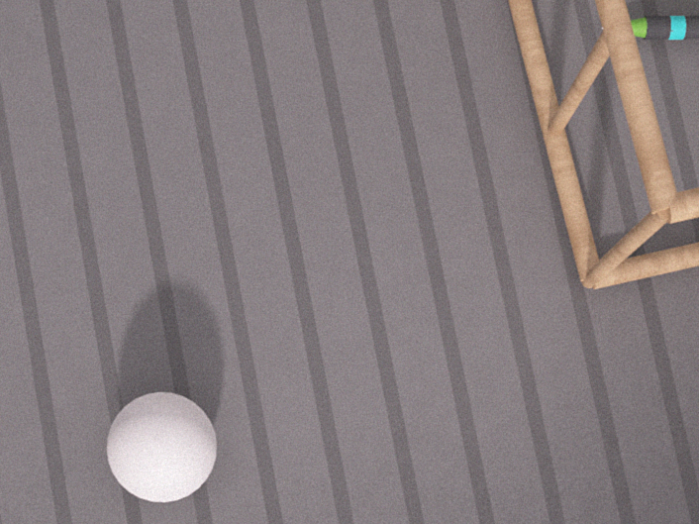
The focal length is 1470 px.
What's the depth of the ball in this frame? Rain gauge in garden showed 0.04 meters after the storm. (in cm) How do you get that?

Real size ≈ 3.4 cm
Edge pixels: (107, 447), (216, 447)
Apparent size = 216 − 107 = 109 px
Depth = focal length × real size ÷ apparent size = 1470 × 3.4 ÷ 109 = 45.9 cm
